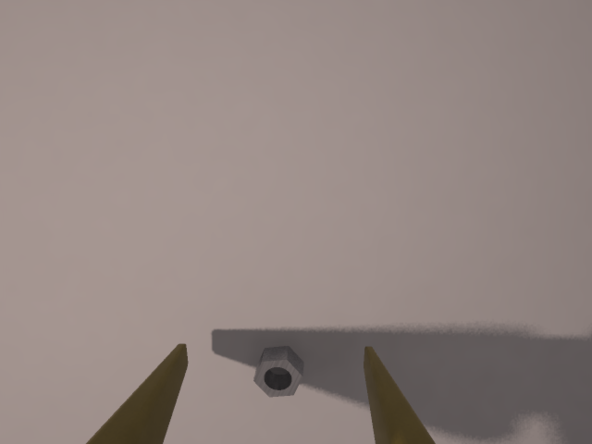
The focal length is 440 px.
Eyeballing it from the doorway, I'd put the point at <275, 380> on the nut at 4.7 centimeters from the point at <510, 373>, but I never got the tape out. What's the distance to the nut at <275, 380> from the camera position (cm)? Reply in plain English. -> The depth of the nut at <275, 380> is 16.6 centimeters.
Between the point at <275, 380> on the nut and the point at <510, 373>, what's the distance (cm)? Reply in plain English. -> A string stretched from the point at <275, 380> on the nut to the point at <510, 373> would measure 8.8 centimeters.
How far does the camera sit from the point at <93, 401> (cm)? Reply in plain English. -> The scene depth at the point at <93, 401> is 18.1 centimeters.
